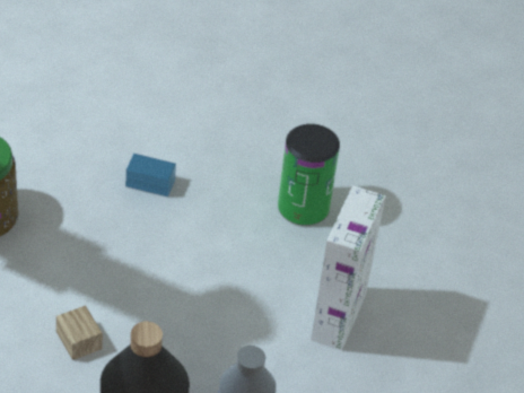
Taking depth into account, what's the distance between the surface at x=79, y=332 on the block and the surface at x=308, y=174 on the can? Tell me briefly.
Approximately 0.34 meters.
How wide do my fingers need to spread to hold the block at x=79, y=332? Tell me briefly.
Something like 0.05 meters.
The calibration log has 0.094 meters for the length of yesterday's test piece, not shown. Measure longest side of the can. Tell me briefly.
It comes to about 0.13 meters.
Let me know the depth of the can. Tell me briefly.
Looks like 1.91 meters.
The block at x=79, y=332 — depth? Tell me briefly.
Estimated at 1.84 meters.
